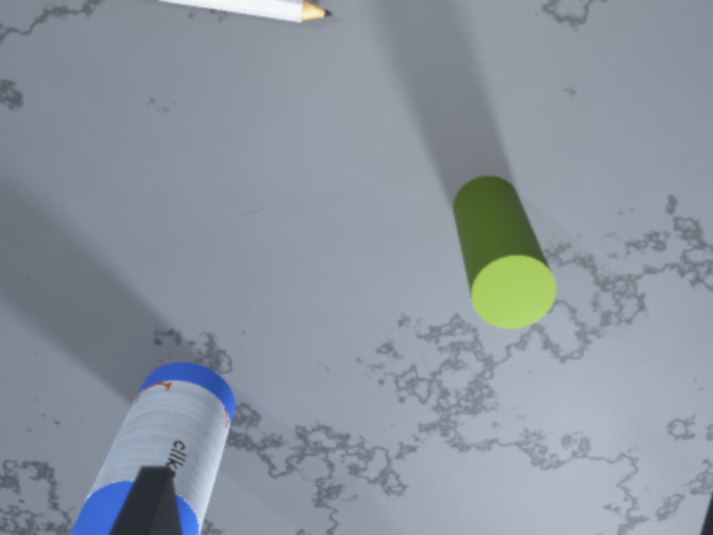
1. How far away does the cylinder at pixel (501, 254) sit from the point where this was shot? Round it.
Estimated at 10 in.
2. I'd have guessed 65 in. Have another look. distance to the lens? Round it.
Close to 10 in.
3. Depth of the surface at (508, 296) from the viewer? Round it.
Estimated at 10 in.
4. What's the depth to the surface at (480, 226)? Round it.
11 in from the camera.
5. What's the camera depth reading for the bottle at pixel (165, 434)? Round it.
Roughly 12 in.
